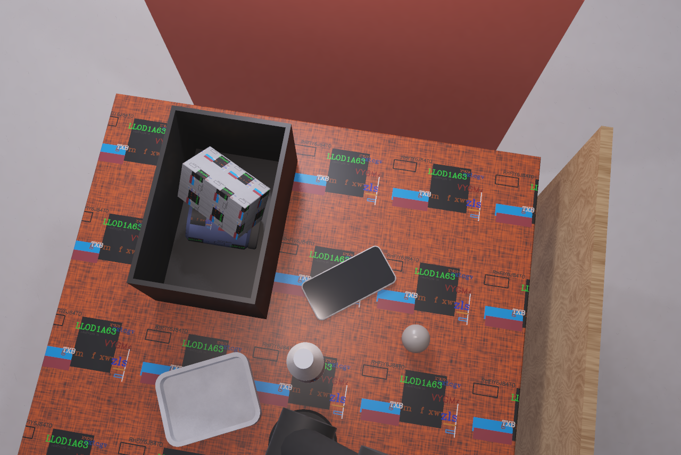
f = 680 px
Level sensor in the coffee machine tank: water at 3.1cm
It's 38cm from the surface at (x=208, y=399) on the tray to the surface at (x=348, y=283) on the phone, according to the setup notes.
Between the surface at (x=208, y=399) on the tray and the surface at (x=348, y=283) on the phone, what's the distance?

38cm.

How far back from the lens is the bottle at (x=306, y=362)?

124.1cm.

